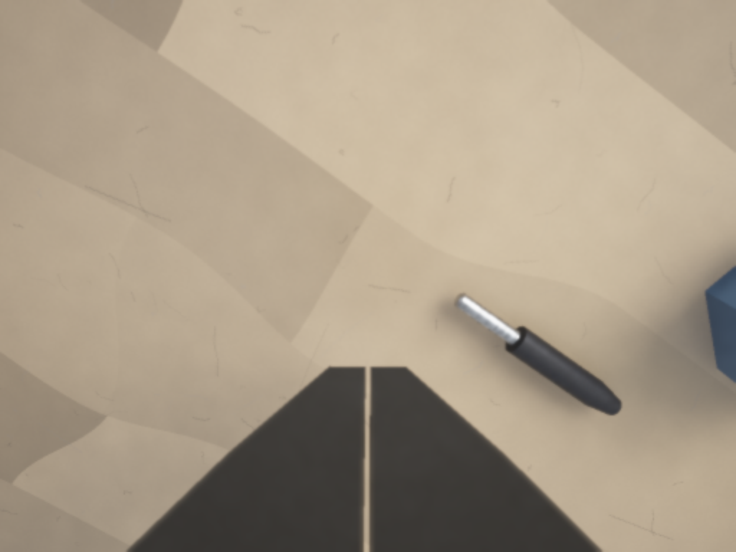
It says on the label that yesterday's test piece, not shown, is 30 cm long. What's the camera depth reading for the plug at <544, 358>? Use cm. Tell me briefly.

Looks like 10.7 cm.

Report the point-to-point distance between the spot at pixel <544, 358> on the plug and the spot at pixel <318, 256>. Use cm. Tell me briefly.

Close to 5.9 cm.

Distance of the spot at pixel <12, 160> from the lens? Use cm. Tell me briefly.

10.6 cm.

